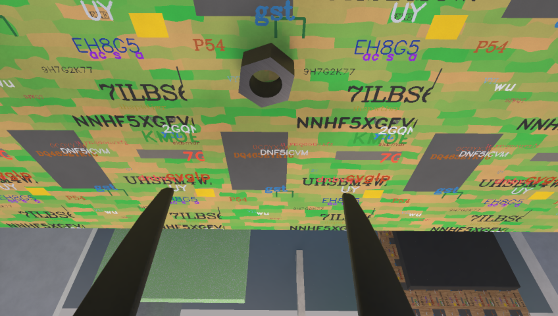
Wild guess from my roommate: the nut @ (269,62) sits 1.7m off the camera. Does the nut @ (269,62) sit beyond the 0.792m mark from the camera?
no
